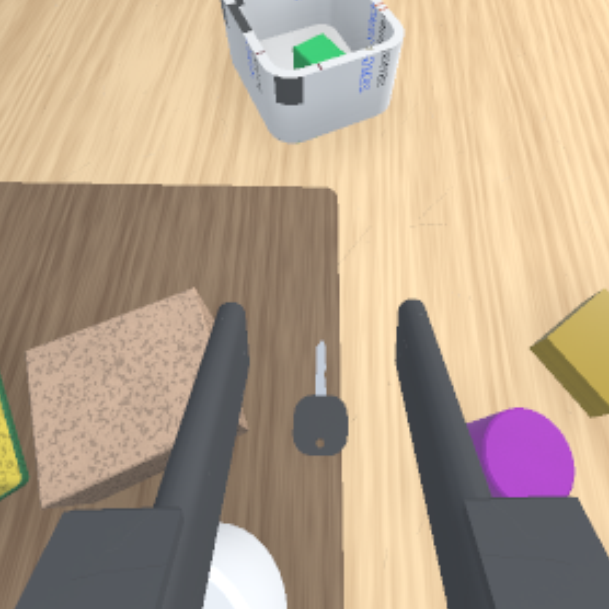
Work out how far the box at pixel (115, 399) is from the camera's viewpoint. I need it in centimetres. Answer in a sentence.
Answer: The box at pixel (115, 399) sits 20 cm from the camera.
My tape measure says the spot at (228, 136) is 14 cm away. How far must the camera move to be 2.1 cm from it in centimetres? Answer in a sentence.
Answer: Going by the figure you gave, it's 11.9 cm.
